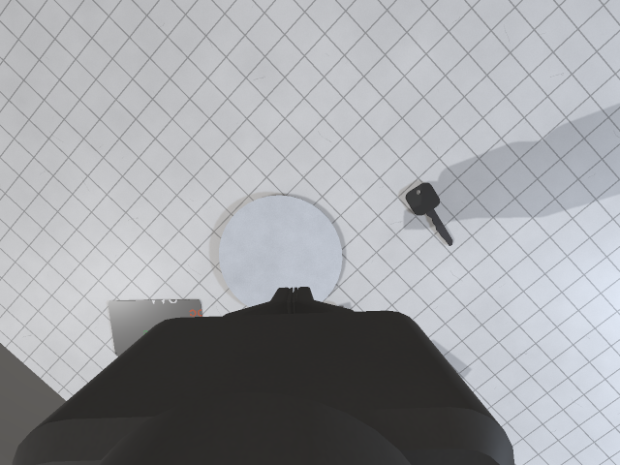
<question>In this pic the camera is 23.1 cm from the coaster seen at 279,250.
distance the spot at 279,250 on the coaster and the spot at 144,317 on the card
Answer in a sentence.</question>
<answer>As the crow flies, the spot at 279,250 on the coaster to the spot at 144,317 on the card is 14 cm.</answer>
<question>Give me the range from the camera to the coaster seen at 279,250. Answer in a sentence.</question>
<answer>Measured from the camera, the coaster seen at 279,250 is 23.1 cm away.</answer>
